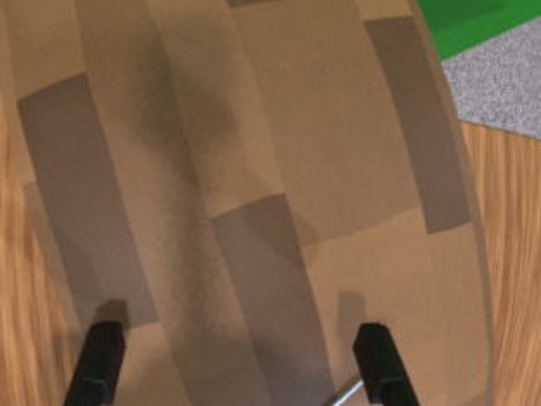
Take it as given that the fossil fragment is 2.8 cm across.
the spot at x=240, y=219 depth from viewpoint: 16.8 cm.
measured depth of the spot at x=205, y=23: 16.4 cm.
